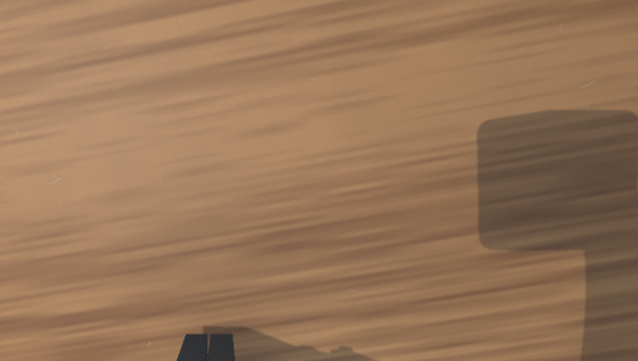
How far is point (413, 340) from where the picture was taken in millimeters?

163

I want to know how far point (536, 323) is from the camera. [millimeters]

171

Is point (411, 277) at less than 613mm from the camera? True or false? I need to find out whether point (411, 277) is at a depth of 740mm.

true

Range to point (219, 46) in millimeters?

134

